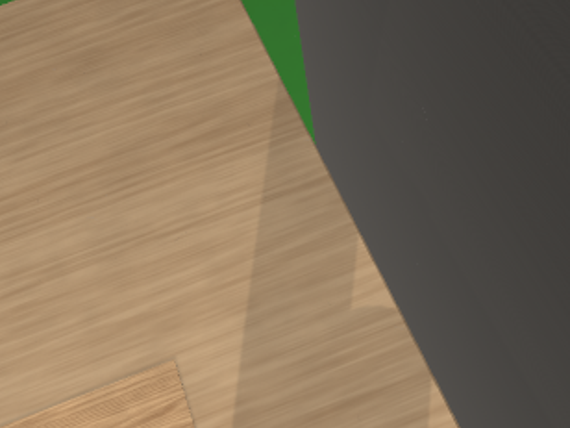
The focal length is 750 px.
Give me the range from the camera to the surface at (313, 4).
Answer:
The camera is 89 centimeters from the surface at (313, 4).
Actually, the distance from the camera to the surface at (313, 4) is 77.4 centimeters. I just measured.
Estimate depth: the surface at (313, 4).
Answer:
77.4 centimeters, as you mentioned.
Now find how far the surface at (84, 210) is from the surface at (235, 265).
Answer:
Straight line: 13.2 centimeters.
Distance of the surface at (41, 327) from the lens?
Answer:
Depth: 51.6 centimeters.
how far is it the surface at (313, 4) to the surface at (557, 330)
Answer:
I get 44.6 centimeters.
